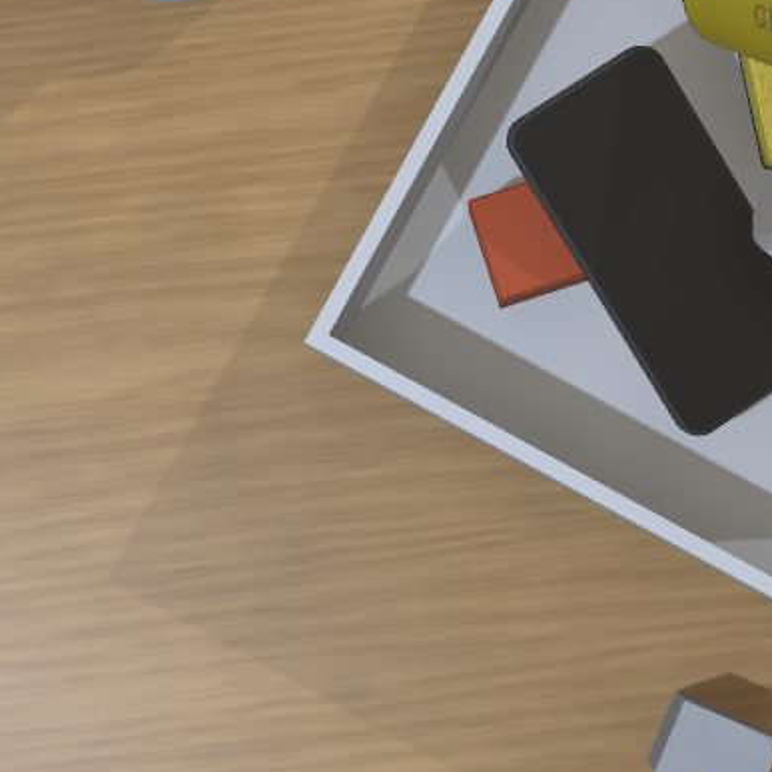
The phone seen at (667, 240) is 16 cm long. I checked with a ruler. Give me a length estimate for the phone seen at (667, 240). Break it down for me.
Real span = 16.0 cm (as stated)
No estimate is needed, so the answer is 16.0 cm.
